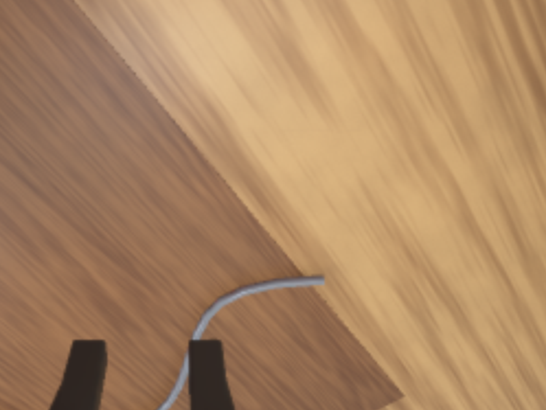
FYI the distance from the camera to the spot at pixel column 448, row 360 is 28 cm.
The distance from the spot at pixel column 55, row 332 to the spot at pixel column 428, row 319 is 19.2 cm.
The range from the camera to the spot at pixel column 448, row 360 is 28 cm.
